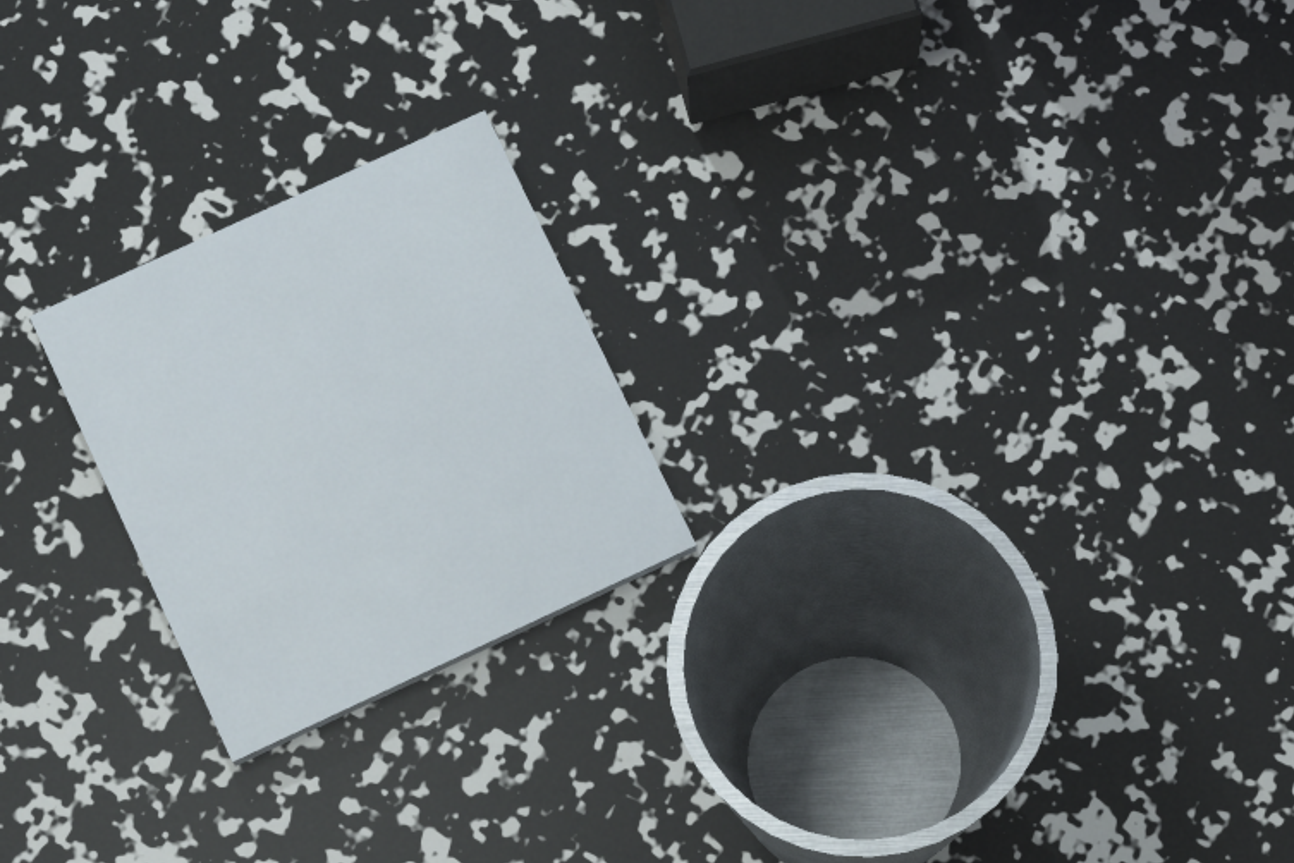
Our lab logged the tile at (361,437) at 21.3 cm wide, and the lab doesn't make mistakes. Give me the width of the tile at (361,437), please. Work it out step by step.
Physical size = 21.3 cm (as stated)
There's nothing to calculate: the width is 21.3 cm.
